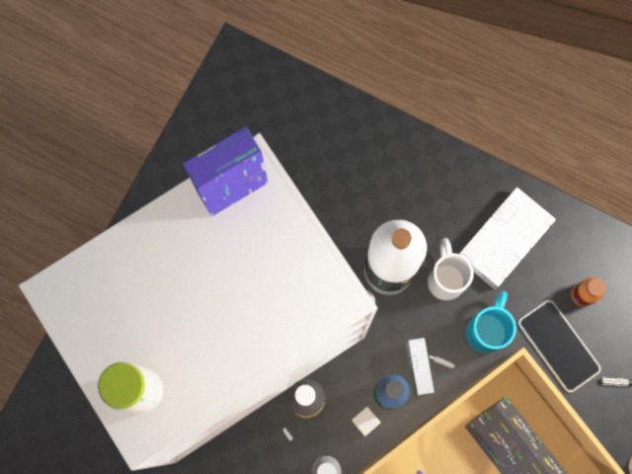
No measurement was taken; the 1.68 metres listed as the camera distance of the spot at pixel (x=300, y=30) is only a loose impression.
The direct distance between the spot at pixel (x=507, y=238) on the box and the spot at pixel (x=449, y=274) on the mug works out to 0.12 metres.
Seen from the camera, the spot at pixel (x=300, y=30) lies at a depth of 2.84 metres.
